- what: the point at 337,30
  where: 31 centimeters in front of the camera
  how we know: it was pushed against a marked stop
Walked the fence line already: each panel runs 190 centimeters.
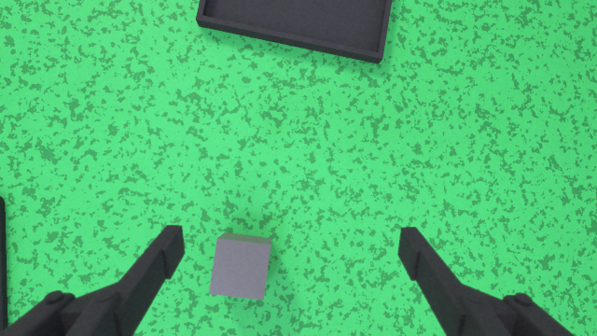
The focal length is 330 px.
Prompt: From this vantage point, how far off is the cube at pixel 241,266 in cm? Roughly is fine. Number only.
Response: 25

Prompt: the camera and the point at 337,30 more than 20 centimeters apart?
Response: yes

